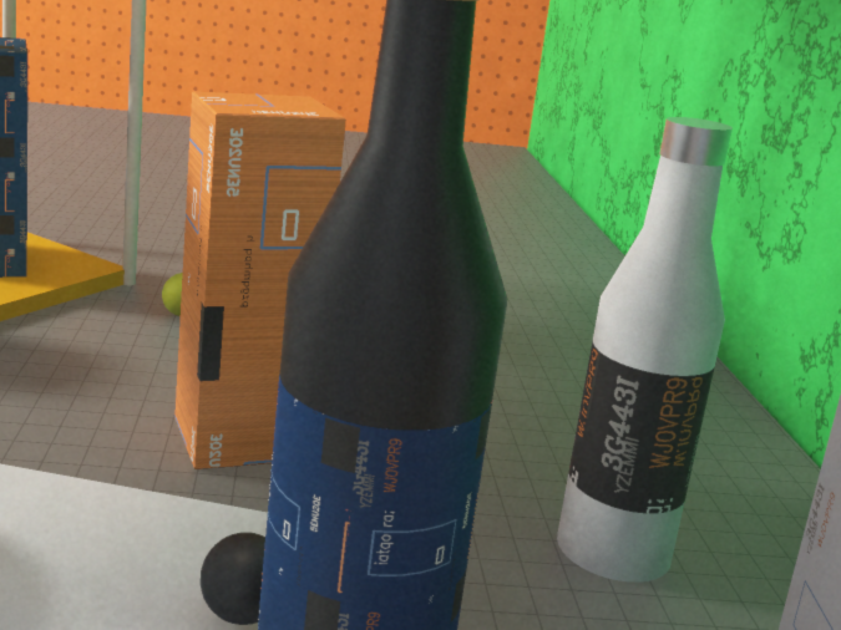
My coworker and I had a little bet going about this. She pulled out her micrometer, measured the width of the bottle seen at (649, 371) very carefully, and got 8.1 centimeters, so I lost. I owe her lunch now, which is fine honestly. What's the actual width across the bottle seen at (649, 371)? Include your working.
Real size = 8.1 cm (from the question)
So the width is 8.1 cm.
